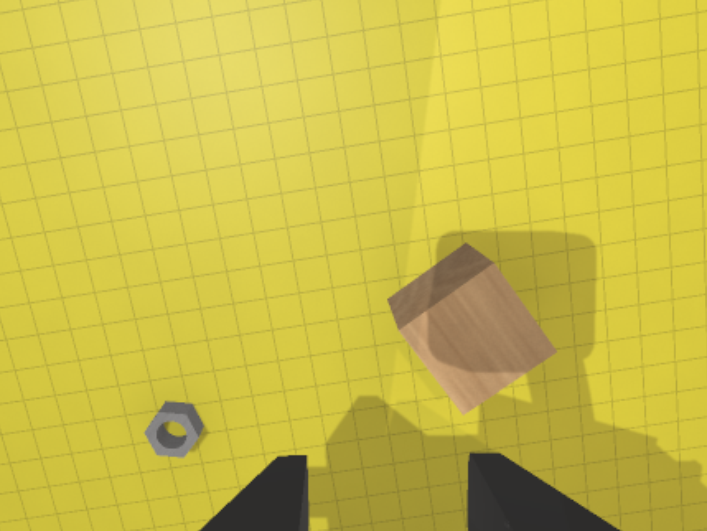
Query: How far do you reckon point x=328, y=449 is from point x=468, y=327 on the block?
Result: My estimate is 76 mm.
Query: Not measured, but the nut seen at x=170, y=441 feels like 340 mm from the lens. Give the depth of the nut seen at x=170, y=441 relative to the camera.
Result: Looks like 193 mm.
